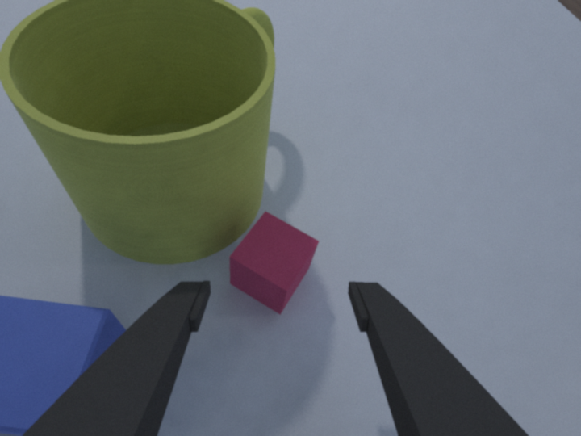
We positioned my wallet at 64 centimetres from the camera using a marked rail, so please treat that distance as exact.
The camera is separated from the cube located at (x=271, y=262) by 15.1 centimetres.
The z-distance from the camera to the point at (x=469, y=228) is 20.7 centimetres.
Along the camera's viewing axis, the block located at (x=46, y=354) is 11.4 centimetres out.
